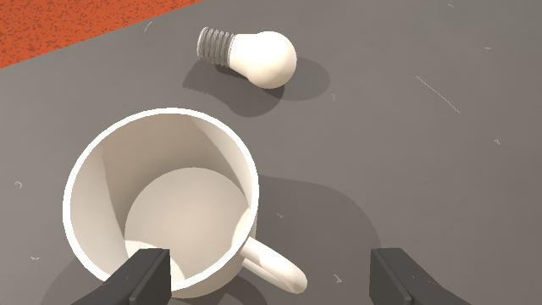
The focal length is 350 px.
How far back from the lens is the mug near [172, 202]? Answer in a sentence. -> Along the camera's viewing axis, the mug near [172, 202] is 241 millimetres out.
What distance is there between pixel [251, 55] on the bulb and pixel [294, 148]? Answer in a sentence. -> The vector from pixel [251, 55] on the bulb to pixel [294, 148] has a length of 75 millimetres.
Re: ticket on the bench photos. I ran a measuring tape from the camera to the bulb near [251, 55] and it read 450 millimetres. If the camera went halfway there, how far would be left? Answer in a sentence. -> That would be 225 millimetres.
